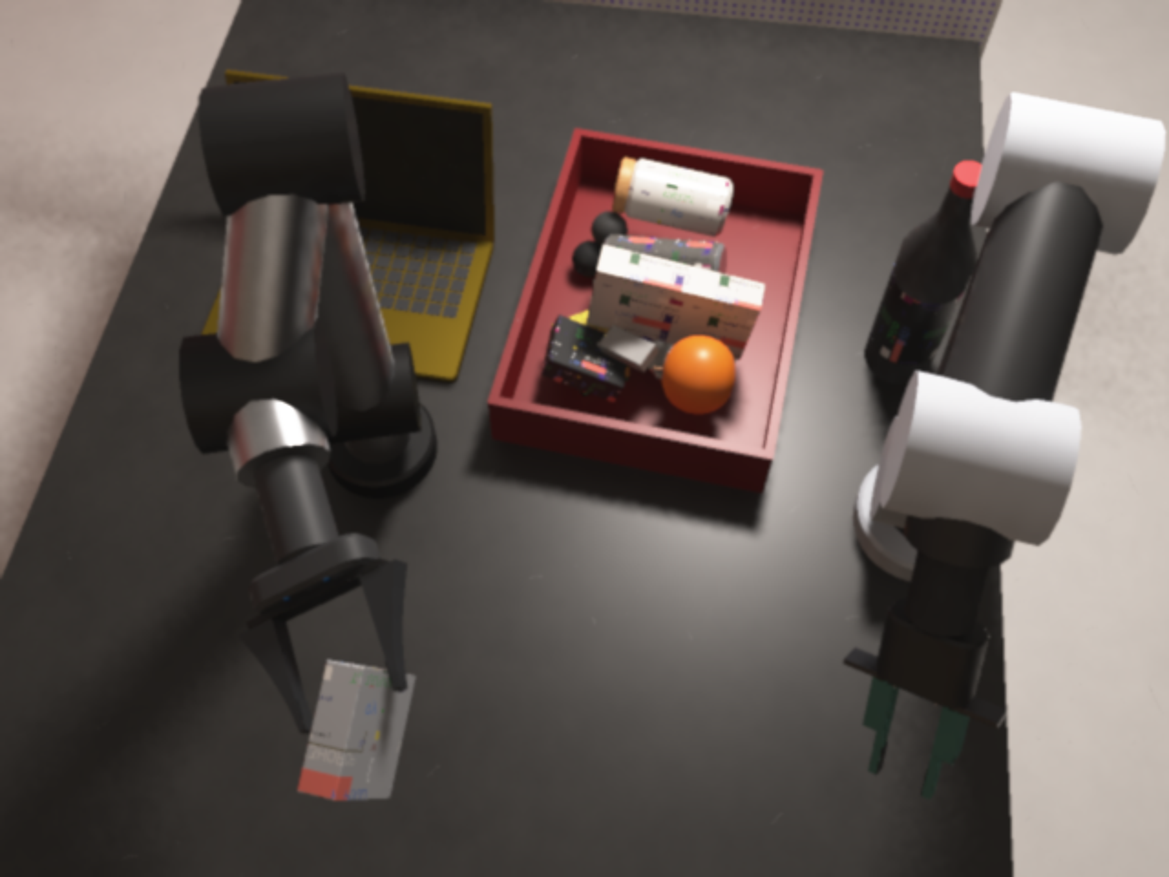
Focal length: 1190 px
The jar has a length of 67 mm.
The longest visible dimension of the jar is 67 mm.
